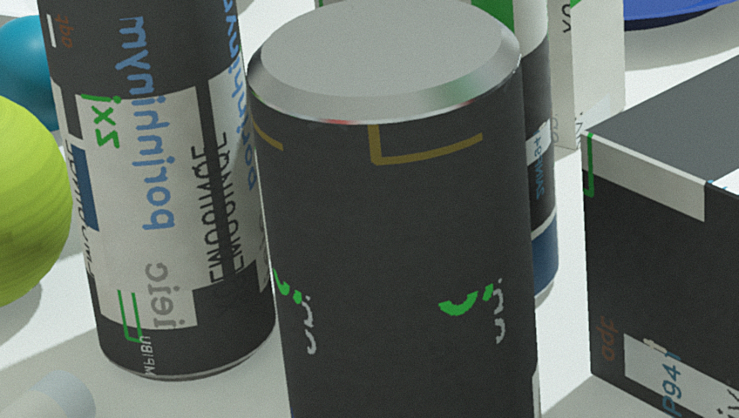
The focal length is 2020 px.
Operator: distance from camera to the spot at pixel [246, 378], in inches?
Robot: The depth is 22.9 in.
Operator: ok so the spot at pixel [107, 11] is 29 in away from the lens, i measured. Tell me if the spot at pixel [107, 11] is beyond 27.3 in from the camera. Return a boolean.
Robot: true
